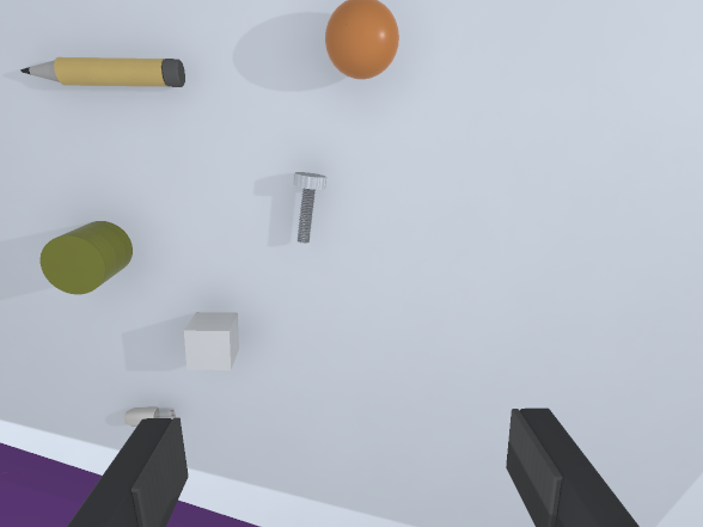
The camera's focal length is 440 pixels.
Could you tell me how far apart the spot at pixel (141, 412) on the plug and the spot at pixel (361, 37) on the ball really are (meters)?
0.345 m or so.
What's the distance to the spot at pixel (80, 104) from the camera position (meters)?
Maybe 0.315 m.
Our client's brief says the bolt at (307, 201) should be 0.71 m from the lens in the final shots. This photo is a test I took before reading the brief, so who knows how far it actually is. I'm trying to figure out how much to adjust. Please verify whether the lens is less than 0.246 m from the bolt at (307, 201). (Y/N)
N.
